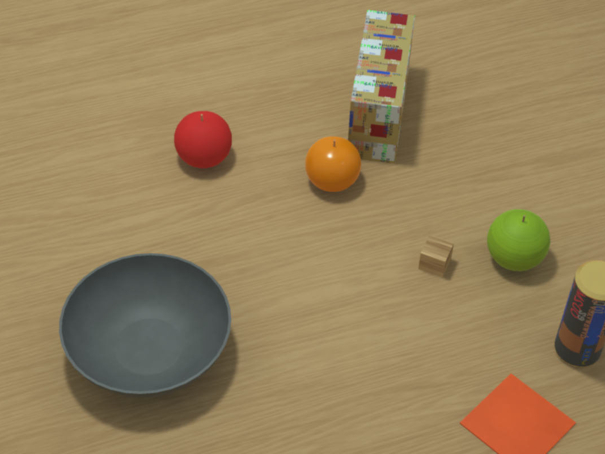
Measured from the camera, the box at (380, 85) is 1.56 metres away.
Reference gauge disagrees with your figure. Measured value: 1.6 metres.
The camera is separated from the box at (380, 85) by 1.6 metres.
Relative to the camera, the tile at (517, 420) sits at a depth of 1.41 metres.
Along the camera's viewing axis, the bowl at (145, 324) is 1.48 metres out.
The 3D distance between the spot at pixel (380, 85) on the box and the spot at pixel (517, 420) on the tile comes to 0.46 metres.
